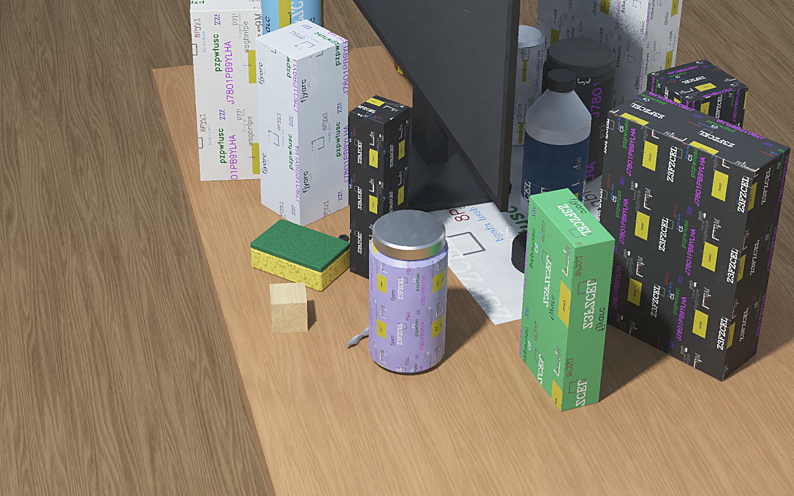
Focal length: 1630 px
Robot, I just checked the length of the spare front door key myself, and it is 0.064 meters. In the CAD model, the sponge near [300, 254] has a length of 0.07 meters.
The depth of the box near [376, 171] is 1.16 meters.
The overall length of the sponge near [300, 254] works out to 0.07 meters.
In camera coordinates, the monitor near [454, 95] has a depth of 1.22 meters.
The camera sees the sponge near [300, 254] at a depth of 1.2 meters.
